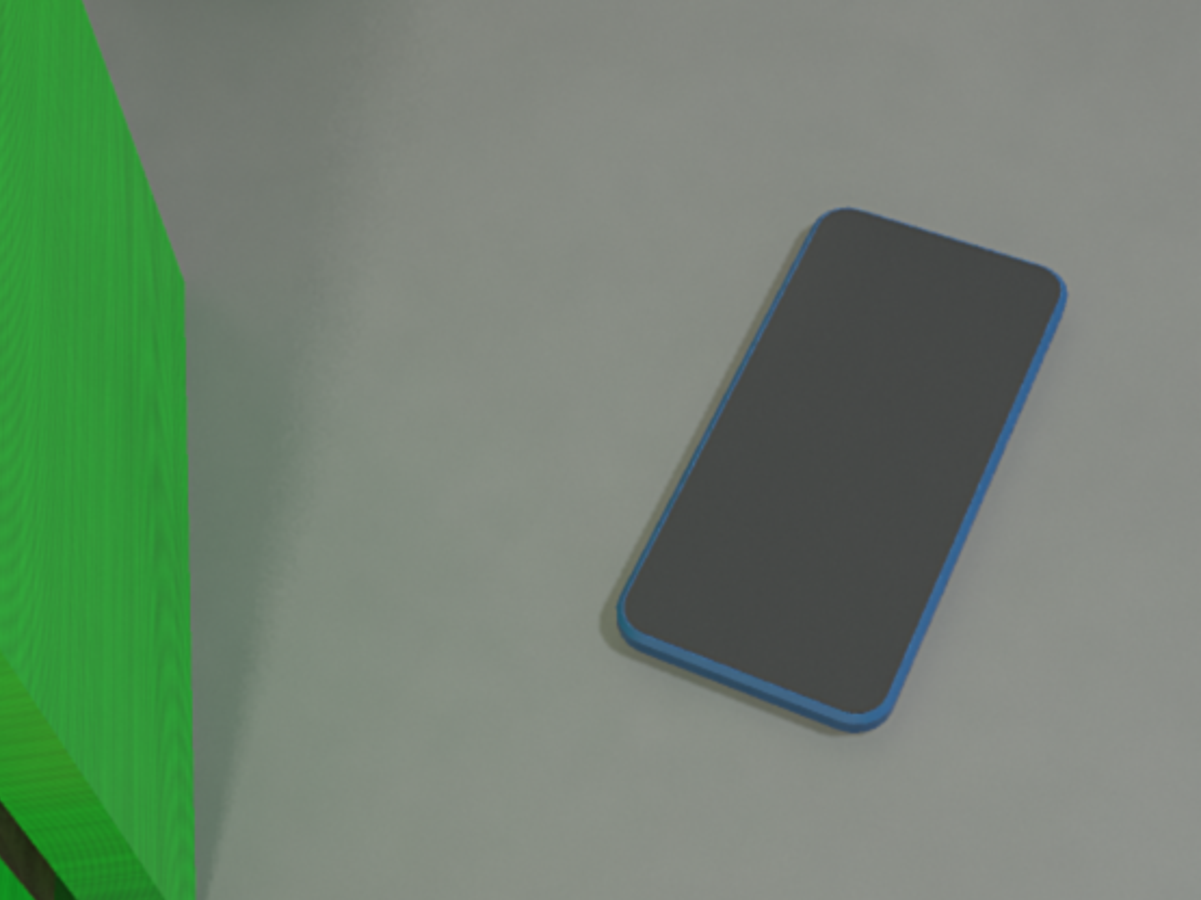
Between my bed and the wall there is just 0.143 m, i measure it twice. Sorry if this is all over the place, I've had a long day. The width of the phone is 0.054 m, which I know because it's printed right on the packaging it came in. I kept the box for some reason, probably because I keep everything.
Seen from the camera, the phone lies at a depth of 0.378 m.
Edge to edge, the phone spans 0.054 m.
